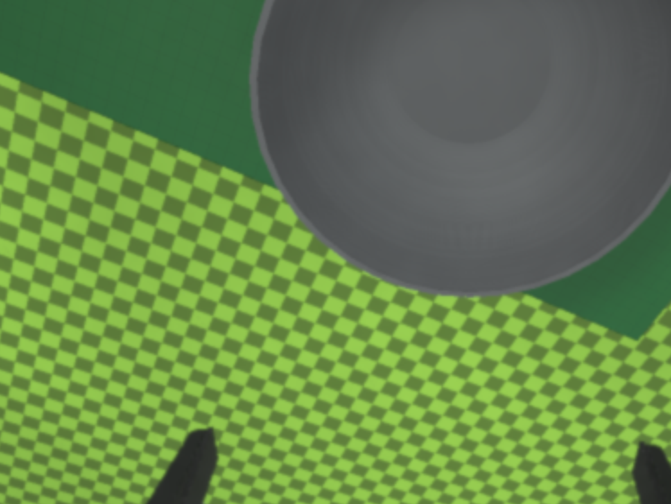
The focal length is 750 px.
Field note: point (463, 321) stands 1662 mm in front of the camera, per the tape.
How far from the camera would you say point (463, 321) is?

1662 mm

